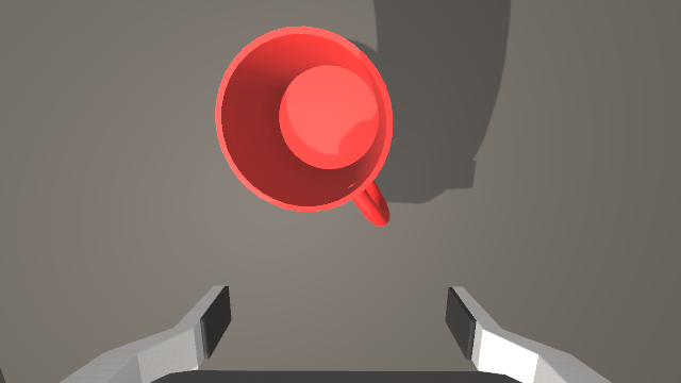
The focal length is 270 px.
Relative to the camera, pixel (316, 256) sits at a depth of 27.1 cm.
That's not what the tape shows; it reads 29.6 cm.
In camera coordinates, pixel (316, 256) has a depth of 29.6 cm.
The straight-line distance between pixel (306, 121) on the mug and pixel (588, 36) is 23.6 cm.
